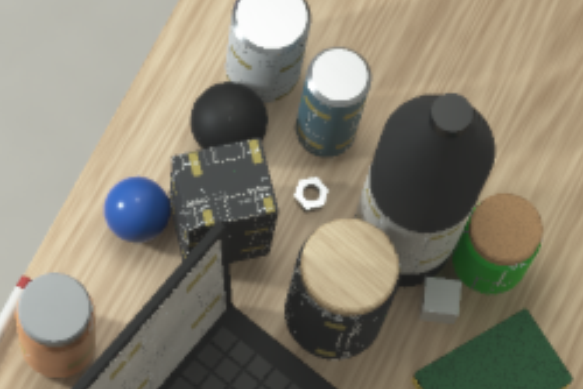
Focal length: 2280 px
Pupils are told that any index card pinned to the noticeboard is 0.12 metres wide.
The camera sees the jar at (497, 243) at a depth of 1.9 metres.
